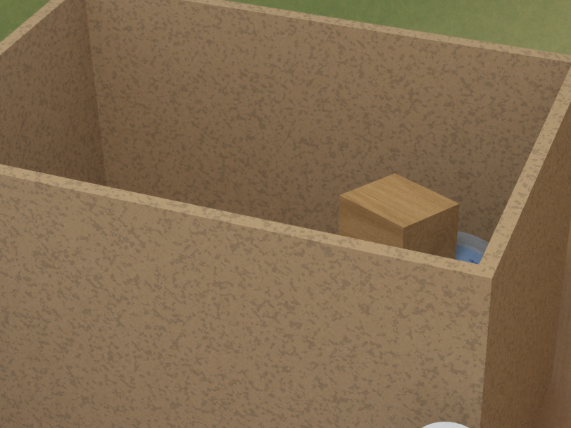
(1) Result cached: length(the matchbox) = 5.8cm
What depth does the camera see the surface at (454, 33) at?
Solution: ~267.7cm
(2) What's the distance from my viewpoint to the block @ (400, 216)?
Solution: ~69.8cm
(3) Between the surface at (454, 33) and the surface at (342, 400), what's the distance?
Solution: ~211.5cm
